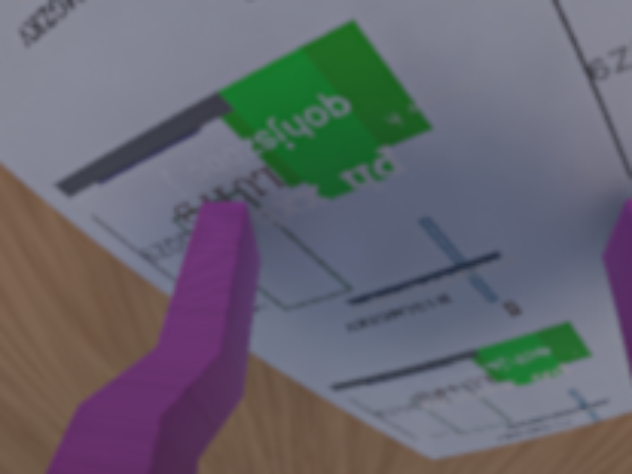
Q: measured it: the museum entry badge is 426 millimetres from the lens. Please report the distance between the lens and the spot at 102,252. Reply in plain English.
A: I'd say 129 millimetres.
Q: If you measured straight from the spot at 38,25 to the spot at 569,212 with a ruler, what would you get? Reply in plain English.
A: Around 95 millimetres.
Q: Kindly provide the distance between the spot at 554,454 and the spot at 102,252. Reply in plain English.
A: About 179 millimetres, straight-line.
